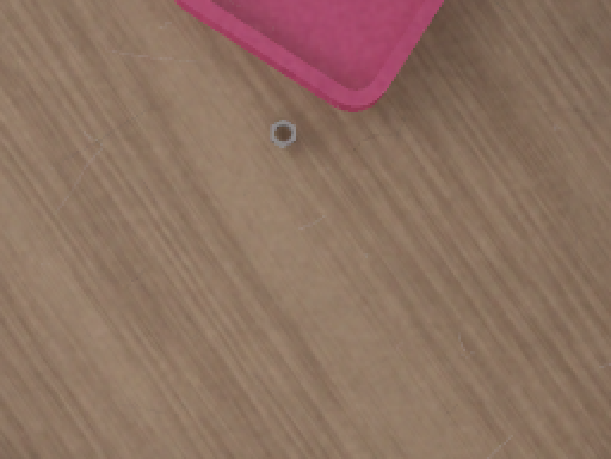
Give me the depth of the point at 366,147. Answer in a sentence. The distance between the lens and the point at 366,147 is 34.9 centimetres.
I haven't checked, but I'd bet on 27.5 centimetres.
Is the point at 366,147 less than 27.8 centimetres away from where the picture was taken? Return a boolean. false
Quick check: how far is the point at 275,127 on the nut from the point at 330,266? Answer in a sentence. The segment joining the point at 275,127 on the nut and the point at 330,266 has a length of 5.9 centimetres.
